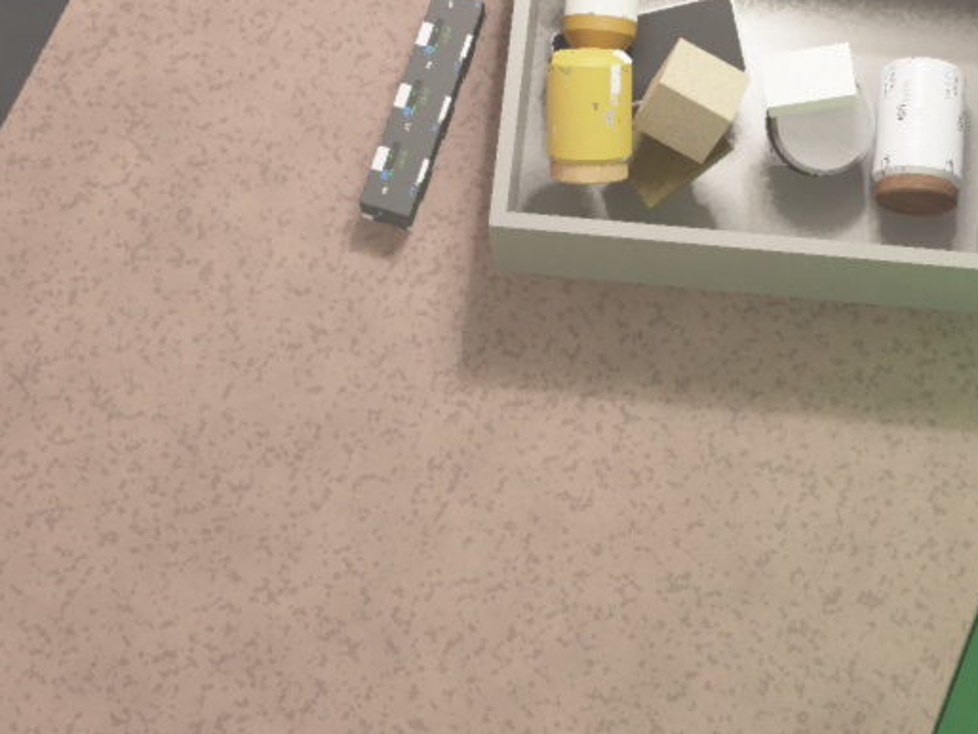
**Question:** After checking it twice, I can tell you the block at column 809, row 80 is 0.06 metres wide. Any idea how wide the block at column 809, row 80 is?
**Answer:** 0.06 metres

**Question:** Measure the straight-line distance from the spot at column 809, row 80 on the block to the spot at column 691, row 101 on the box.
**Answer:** around 0.13 metres

